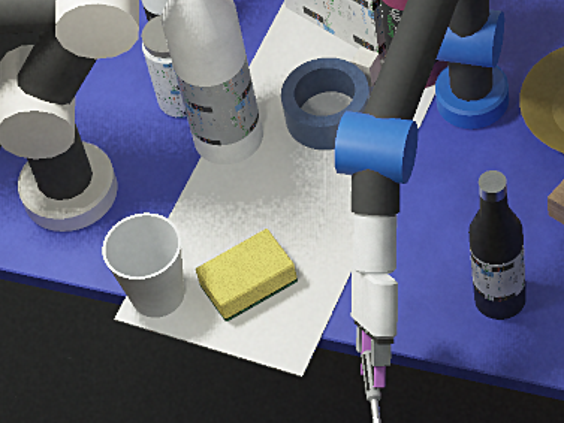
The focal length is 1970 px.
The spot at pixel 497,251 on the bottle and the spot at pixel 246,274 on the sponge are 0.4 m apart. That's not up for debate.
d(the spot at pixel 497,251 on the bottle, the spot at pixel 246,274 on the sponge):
0.4 m
